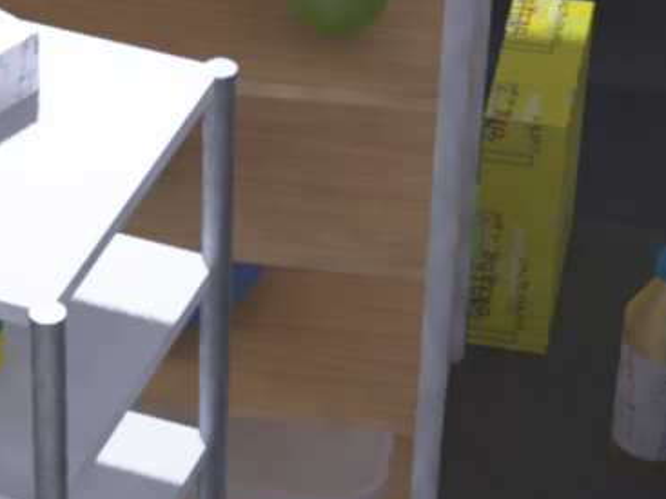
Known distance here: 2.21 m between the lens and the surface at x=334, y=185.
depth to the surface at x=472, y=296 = 2.49 m
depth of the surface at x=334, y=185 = 2.21 m
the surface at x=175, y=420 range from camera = 2.41 m
